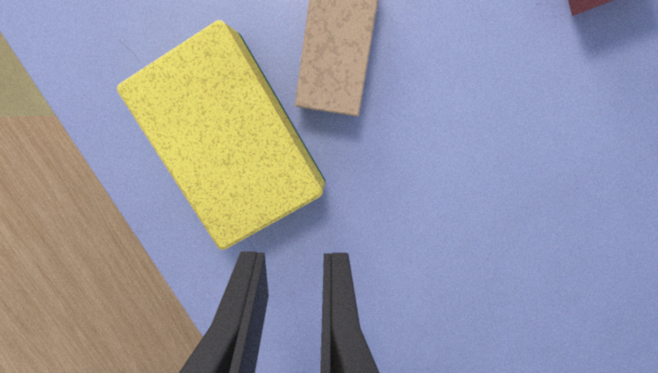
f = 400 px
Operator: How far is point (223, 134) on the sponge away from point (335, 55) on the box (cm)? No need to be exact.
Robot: The distance is about 7 centimeters.
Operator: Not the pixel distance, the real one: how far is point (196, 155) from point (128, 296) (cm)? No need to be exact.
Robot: About 62 centimeters apart.
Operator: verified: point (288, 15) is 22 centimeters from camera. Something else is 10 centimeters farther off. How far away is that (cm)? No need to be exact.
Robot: That would be 32 centimeters.
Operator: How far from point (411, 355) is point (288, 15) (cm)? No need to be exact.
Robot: Straight line: 22 centimeters.
